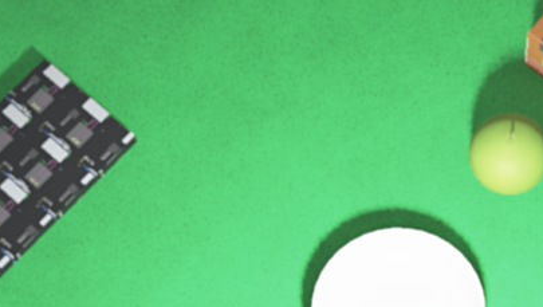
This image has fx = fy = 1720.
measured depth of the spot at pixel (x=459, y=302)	1.68 m.
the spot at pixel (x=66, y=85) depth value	1.81 m.
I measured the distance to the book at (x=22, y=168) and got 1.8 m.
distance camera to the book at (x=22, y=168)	1.8 m.
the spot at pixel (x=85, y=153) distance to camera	1.8 m.
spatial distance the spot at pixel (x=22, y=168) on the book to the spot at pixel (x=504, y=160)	0.5 m.
